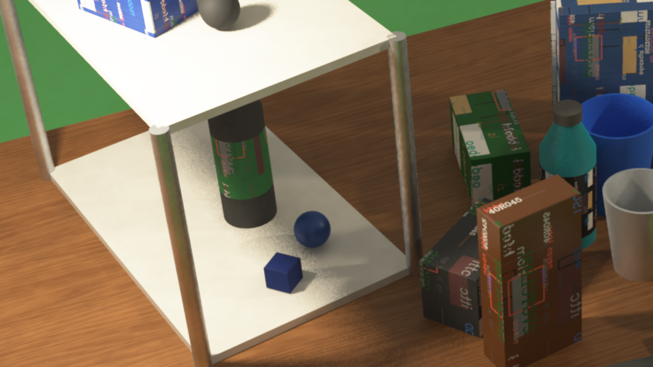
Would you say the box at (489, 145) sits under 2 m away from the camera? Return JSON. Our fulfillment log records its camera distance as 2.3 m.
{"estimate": false}
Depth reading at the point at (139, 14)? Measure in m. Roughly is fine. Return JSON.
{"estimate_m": 2.1}
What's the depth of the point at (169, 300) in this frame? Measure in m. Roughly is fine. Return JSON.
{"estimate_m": 2.2}
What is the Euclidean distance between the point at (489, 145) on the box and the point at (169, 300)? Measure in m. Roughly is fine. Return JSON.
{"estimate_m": 0.5}
